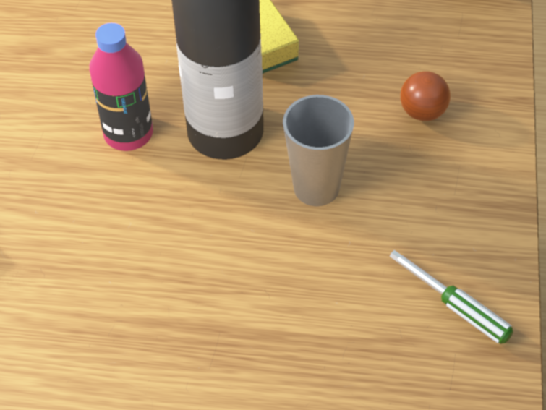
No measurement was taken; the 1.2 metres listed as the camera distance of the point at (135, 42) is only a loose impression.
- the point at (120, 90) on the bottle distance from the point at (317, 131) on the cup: 0.21 metres
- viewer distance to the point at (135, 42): 1.41 metres
